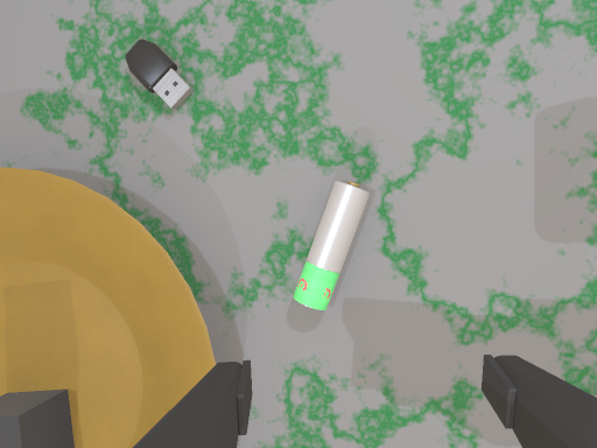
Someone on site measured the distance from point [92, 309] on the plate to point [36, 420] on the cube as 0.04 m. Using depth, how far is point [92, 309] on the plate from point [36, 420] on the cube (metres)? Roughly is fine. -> 0.04 m
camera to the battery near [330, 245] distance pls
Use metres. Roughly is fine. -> 0.16 m
